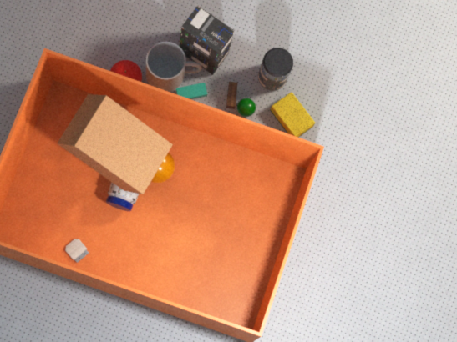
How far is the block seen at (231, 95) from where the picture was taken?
approximately 2.7 m
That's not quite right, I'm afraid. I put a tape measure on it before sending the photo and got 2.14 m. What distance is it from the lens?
2.14 m
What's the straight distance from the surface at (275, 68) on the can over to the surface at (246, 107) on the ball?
approximately 0.09 m
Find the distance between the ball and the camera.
approximately 2.12 m
